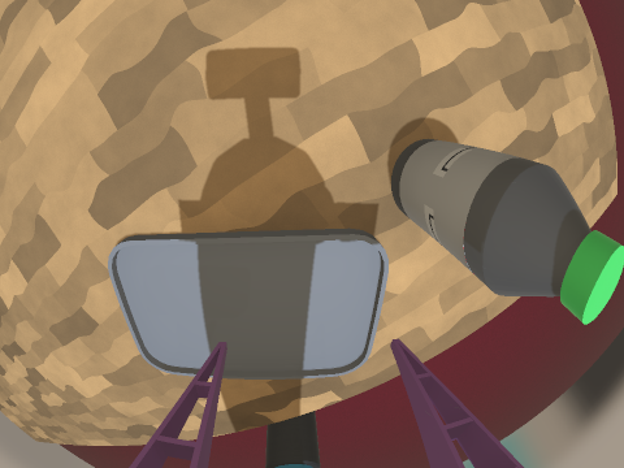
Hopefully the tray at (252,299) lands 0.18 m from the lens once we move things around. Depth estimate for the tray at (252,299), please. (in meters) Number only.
0.207

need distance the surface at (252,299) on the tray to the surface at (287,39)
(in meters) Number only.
0.189

